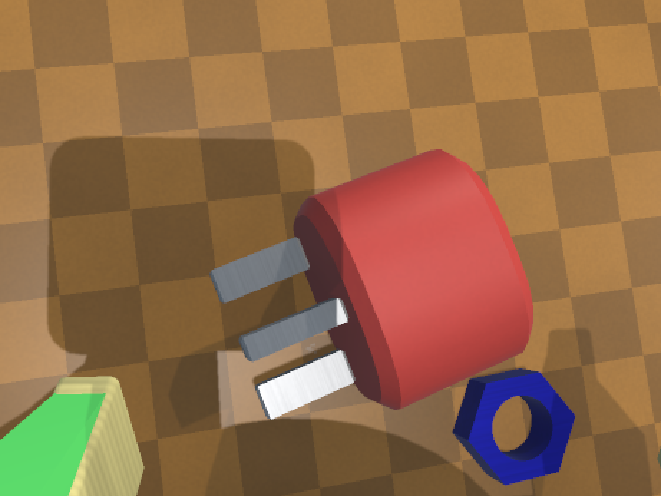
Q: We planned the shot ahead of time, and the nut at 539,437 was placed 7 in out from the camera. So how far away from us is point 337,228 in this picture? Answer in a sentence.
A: It's 5 in away.
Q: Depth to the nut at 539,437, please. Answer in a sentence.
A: It's 7 in away.
